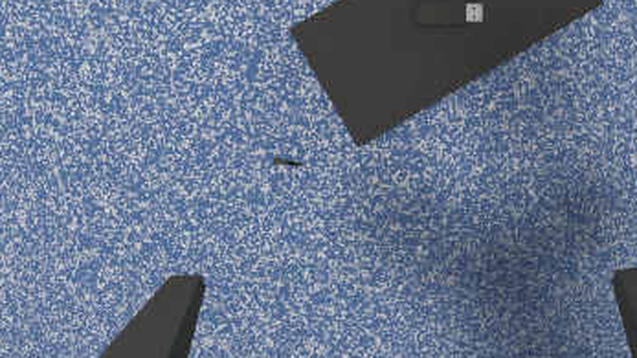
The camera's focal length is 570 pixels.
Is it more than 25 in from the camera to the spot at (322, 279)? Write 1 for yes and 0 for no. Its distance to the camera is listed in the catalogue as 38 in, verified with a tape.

1

